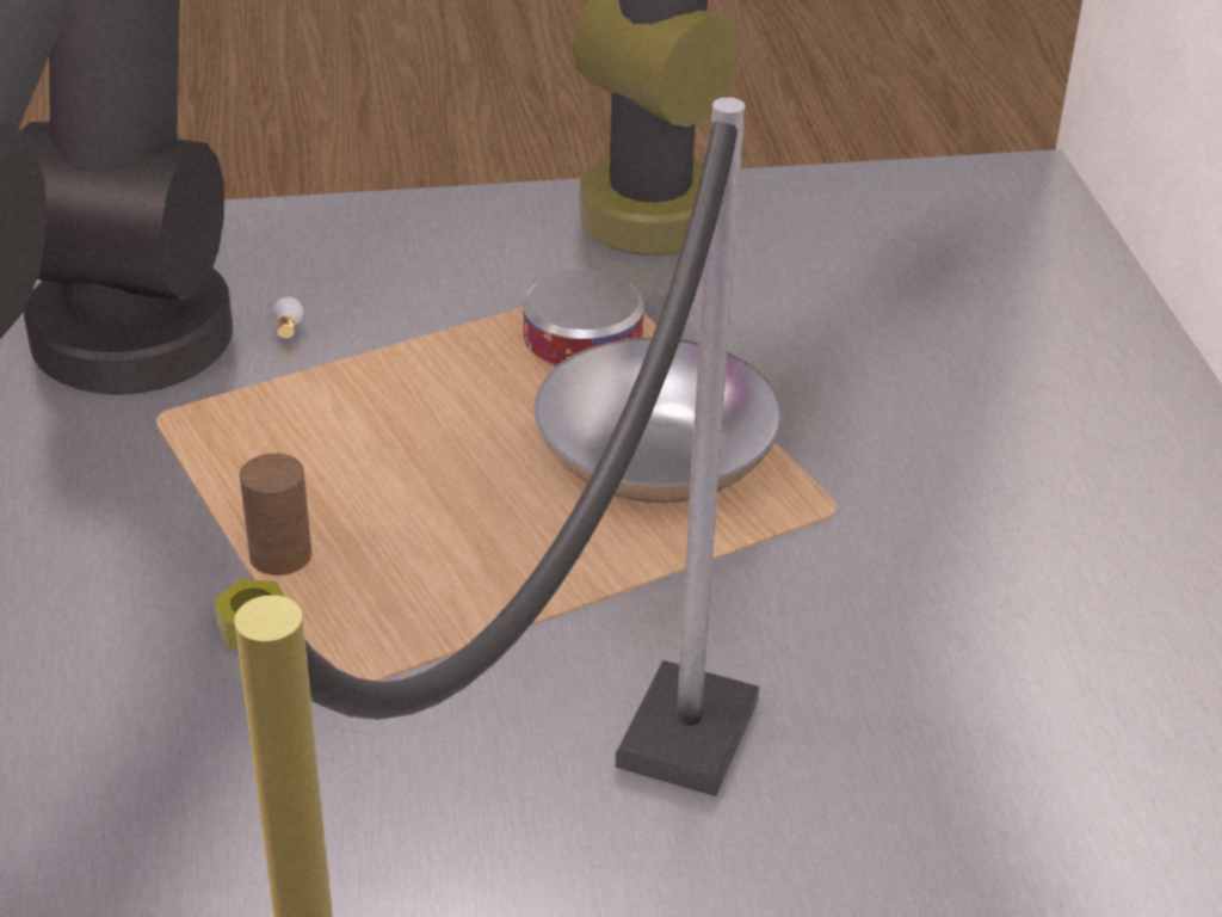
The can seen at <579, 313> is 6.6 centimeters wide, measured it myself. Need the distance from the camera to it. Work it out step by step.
Real size ≈ 6.6 cm (your figure)
Endpoints: (524, 330), (637, 292)
Apparent size = sqrt((637 - 524)^2 + (330 - 292)^2) = 119 px
Focal length ≈ 1960 px
Depth = focal length * real size / apparent size = 1960 * 6.6 / 119 = 108.7 cm
